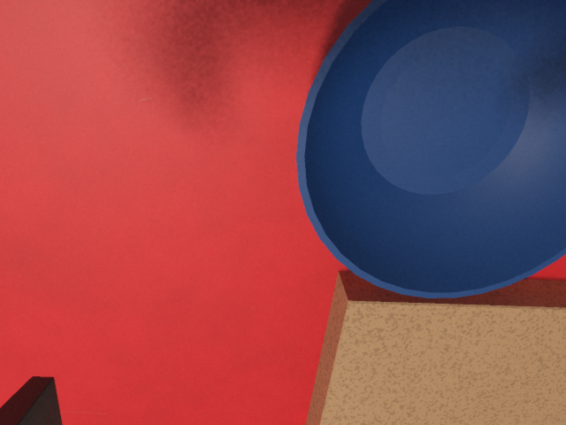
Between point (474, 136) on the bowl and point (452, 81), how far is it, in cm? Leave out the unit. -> 2.8
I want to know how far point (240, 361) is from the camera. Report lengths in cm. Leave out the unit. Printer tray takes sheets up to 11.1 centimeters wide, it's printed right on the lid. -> 29.3
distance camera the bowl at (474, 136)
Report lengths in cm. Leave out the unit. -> 23.9
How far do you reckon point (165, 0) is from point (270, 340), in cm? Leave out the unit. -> 17
